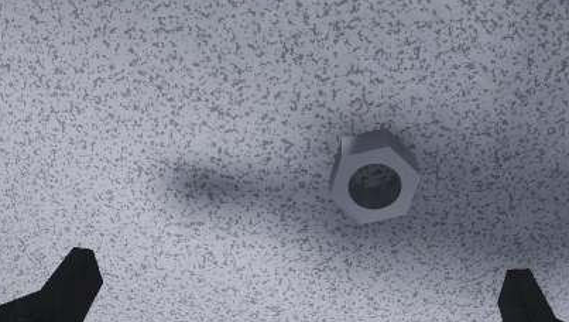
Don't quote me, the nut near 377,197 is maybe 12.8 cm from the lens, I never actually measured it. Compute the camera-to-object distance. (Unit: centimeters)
It's about 16.8 cm away.
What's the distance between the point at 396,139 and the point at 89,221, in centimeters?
Around 12.2 cm.
